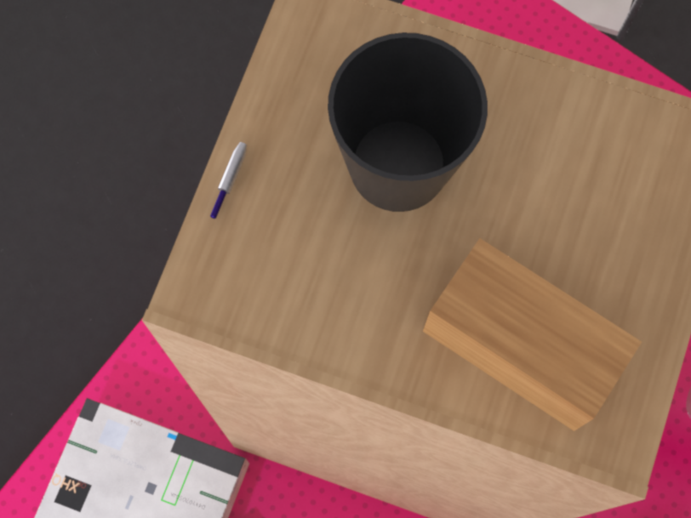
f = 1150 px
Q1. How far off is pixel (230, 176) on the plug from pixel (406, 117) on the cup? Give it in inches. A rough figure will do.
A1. about 4 inches

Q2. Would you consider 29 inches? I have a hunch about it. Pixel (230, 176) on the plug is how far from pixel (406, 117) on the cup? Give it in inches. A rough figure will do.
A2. about 4 inches

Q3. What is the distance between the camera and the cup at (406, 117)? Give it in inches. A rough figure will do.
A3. about 28 inches

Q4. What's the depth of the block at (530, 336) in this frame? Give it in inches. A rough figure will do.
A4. about 24 inches

